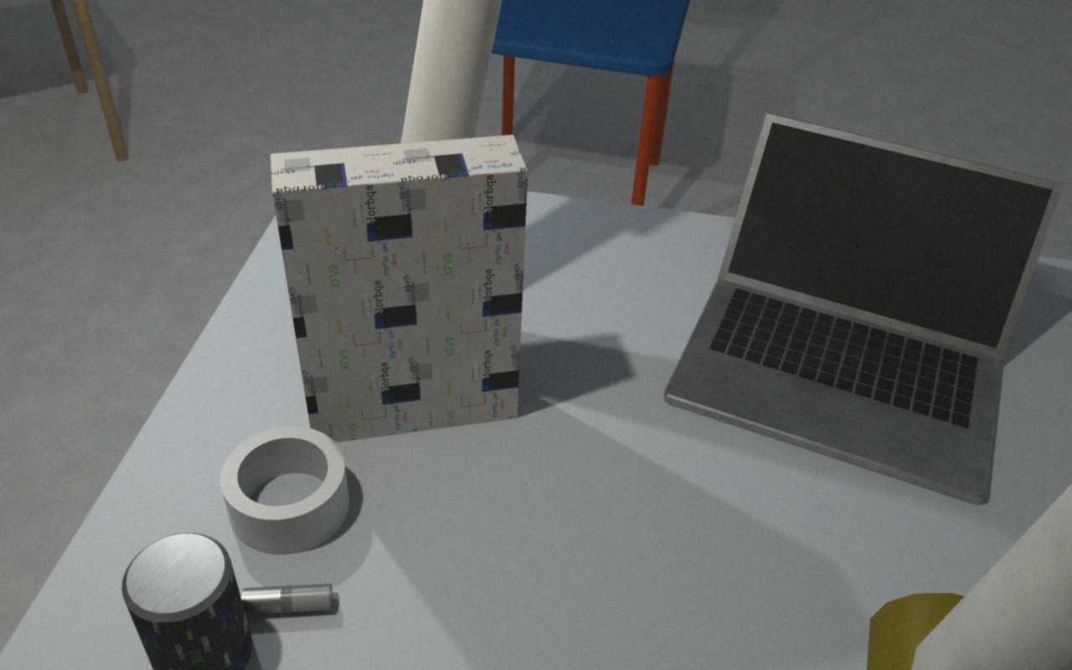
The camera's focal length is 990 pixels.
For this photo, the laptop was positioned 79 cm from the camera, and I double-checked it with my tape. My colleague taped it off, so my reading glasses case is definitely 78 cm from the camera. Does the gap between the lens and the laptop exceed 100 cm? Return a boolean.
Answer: False
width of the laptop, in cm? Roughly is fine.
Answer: Approximately 23 cm
